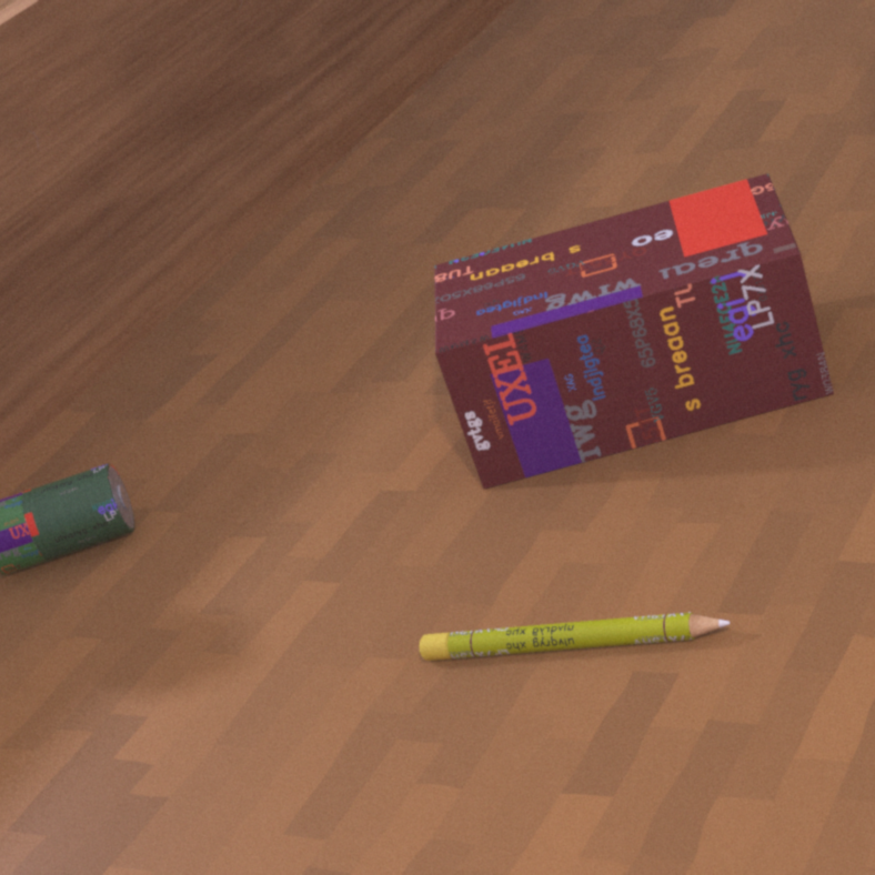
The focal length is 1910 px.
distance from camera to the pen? It's 70.8 cm away.
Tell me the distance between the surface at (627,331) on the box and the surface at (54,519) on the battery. Roughly 27.3 cm in a straight line.
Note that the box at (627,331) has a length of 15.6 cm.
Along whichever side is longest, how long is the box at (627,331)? That's given as 15.6 cm.
